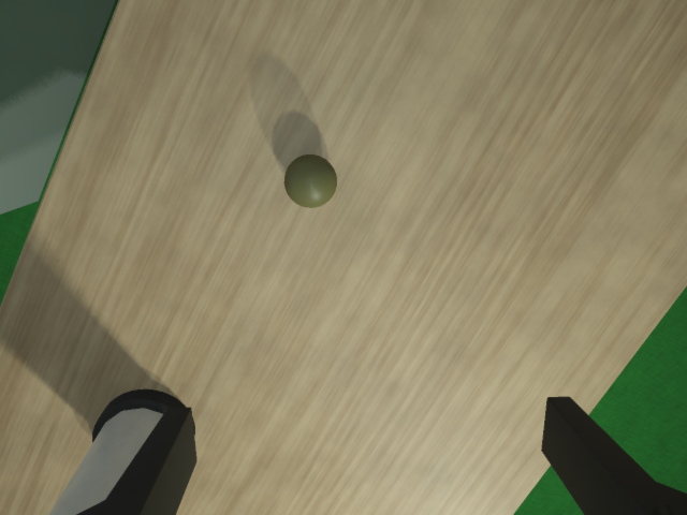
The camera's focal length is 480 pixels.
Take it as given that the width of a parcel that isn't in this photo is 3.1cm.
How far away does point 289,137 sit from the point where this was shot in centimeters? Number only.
39.5

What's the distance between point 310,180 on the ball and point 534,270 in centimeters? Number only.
23.4

